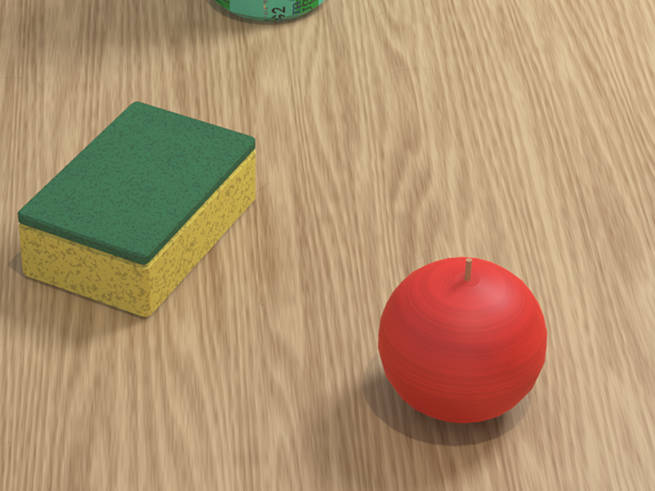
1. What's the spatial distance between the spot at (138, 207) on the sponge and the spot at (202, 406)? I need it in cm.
10.4cm.
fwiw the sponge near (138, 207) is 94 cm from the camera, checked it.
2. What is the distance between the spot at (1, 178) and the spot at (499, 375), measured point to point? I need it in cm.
30.9cm.
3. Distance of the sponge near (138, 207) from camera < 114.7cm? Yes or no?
Yes.
